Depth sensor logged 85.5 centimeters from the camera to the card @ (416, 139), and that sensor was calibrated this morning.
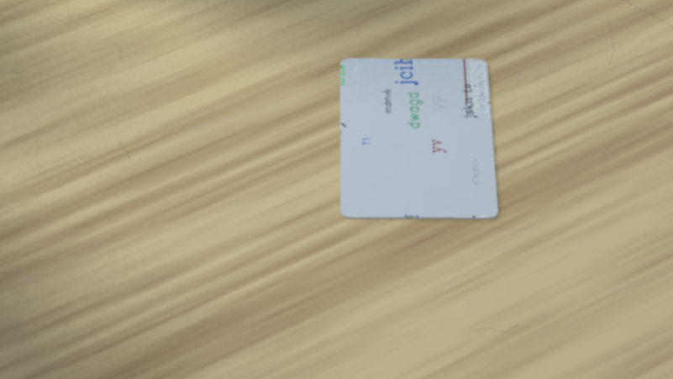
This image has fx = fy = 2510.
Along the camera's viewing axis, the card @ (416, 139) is 85.5 centimeters out.
